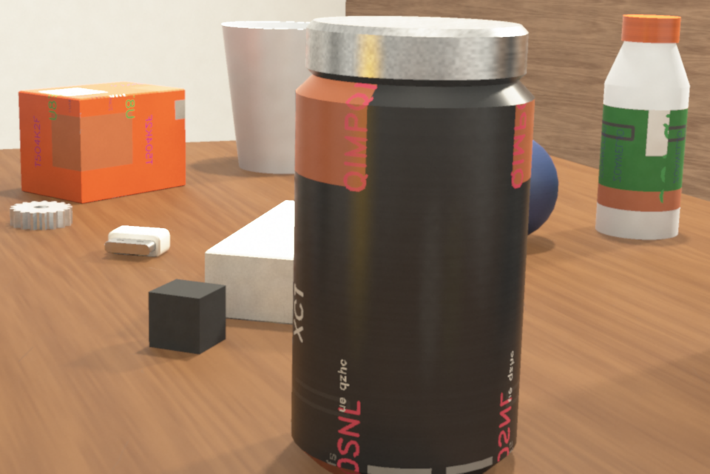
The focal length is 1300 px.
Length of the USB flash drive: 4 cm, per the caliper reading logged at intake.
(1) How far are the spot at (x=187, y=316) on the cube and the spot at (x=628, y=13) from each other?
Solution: approximately 402 cm
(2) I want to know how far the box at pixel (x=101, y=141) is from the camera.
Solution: approximately 75 cm
